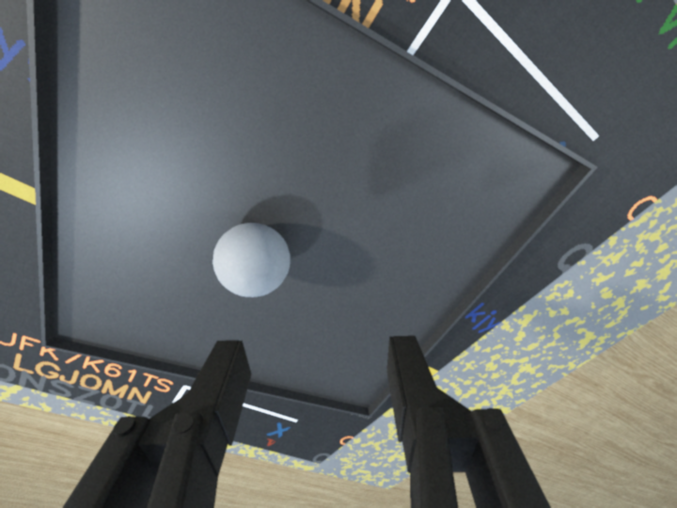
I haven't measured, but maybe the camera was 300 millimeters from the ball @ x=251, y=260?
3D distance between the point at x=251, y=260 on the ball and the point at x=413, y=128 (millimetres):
102
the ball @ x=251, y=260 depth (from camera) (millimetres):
147
